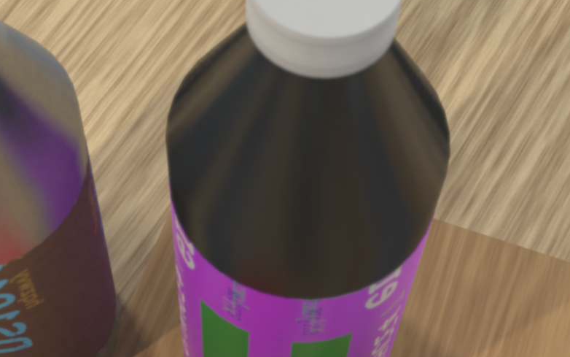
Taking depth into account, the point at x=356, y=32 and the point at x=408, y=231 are 62 mm apart.
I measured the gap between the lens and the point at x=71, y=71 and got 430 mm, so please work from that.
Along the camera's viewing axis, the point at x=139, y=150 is 416 mm out.
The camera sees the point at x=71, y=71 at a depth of 430 mm.
